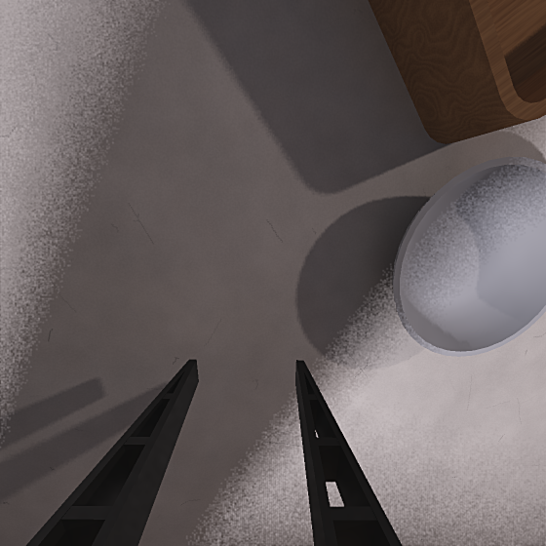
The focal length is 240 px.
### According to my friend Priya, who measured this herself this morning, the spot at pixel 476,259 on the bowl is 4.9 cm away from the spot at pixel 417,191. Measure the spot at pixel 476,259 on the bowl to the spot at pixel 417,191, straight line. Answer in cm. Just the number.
4.9

